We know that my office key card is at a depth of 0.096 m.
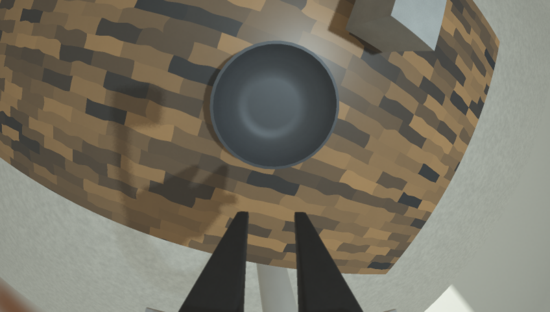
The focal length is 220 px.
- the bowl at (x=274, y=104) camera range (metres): 0.227
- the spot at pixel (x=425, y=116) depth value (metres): 0.265
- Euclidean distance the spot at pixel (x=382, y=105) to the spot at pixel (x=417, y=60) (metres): 0.085
